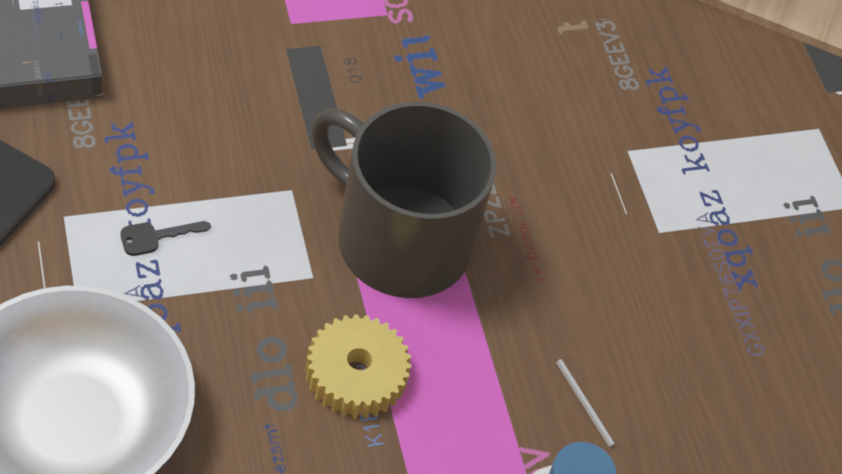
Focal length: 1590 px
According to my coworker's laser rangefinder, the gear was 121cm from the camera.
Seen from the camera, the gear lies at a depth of 121cm.
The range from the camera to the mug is 133cm.
